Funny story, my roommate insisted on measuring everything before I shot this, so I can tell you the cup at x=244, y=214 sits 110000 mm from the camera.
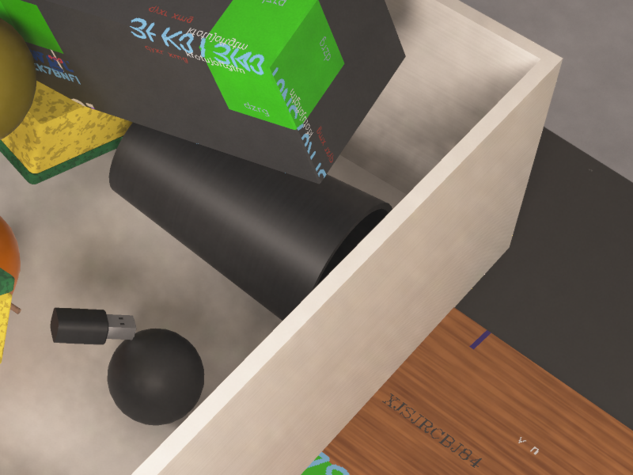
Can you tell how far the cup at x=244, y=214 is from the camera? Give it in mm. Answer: I think there's been a mix-up: it looks like 937 mm, not 110000 mm.
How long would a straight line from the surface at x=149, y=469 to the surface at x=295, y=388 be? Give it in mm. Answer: 100 mm
